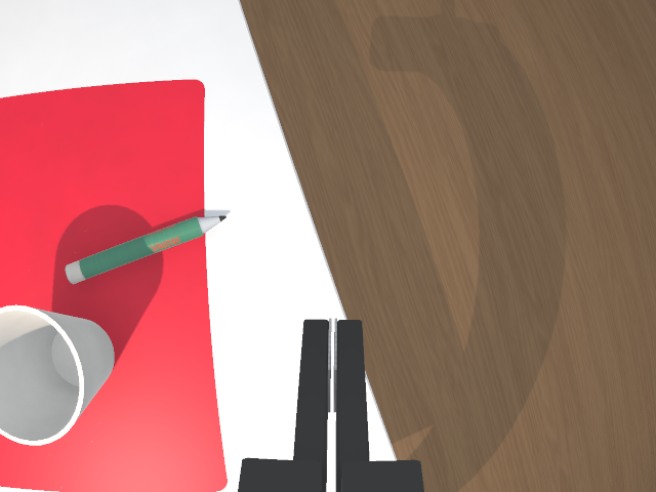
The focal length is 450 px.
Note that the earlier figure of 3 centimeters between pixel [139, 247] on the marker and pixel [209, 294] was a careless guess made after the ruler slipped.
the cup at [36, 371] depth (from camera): 28 centimeters
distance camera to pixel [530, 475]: 109 centimeters
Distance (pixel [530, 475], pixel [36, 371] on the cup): 127 centimeters
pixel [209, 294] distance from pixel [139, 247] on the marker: 7 centimeters
